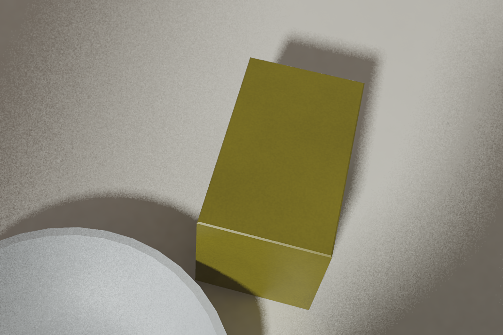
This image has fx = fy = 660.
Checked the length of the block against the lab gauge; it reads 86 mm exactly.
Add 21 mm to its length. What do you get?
107 mm.
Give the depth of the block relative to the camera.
Around 218 mm.
